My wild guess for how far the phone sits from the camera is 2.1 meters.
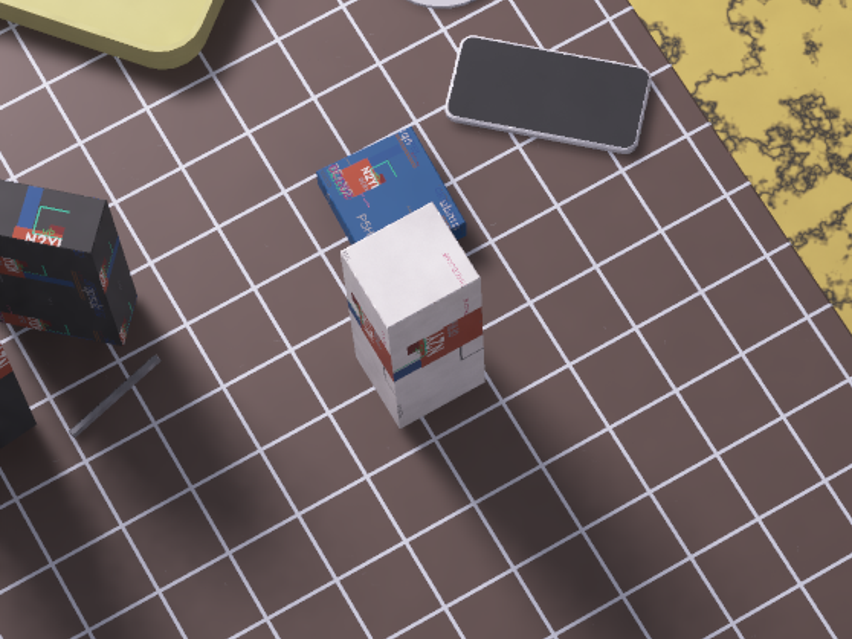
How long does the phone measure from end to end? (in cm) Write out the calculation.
Depth ≈ 233.5 cm
Endpoints: (452, 76), (643, 112)
Size in pixels = √((643 − 452)² + (112 − 76)²) = 194 px
Focal length ≈ 3170 px
Real size = depth × size in pixels ÷ focal length = 233.5 × 194 ÷ 3170 = 14.3 cm
